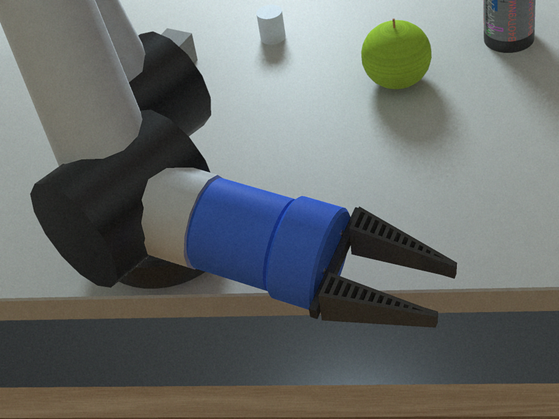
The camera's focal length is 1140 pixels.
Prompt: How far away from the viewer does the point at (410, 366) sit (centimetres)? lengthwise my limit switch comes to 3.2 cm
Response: ~180.1 cm.

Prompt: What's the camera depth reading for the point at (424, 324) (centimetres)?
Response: ~78.9 cm.

